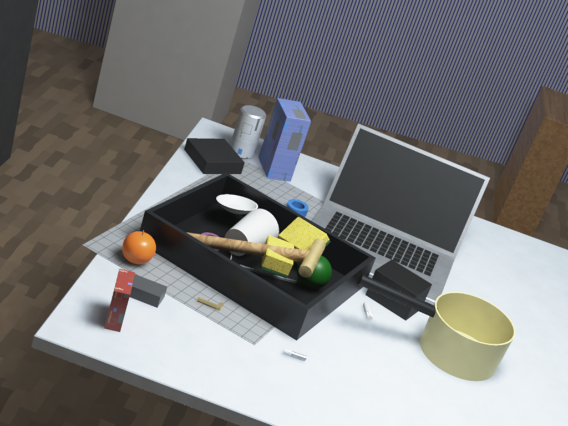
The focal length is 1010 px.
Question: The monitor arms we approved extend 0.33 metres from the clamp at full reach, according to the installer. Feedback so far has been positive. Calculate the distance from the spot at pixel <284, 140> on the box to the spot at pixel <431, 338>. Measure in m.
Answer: 0.67

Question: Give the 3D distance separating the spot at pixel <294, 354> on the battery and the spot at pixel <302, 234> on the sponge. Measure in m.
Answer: 0.3

